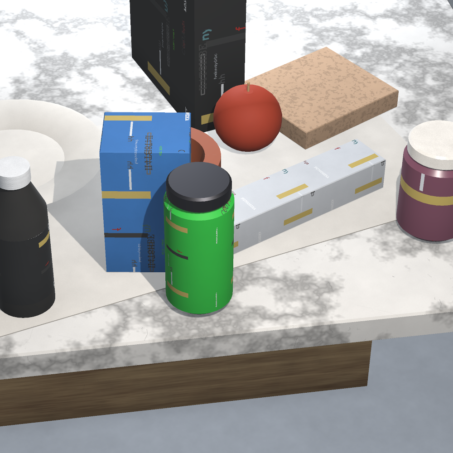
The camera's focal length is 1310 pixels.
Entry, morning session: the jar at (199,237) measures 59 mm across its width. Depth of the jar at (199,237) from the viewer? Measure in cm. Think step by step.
Actual size = 5.9 cm, as given
Opposite edges: (164, 238), (233, 238)
Size in pixels = 233 - 164 = 69 px
Depth = focal length * actual size / size in pixels = 1310 * 5.9 / 69 = 112.0 cm
